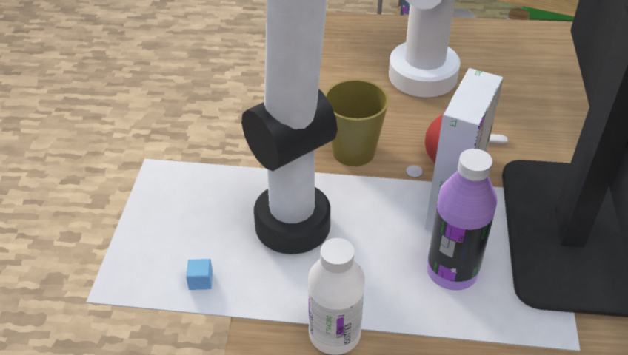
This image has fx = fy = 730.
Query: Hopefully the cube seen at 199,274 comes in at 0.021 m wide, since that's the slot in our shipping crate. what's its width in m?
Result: The width of the cube seen at 199,274 is 0.026 m.
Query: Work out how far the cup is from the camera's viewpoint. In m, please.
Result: The cup is at a depth of 0.861 m.
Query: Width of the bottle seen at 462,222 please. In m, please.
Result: The physical width of the bottle seen at 462,222 comes out to 0.055 m.
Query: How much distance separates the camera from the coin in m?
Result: The coin sits 0.904 m from the camera.
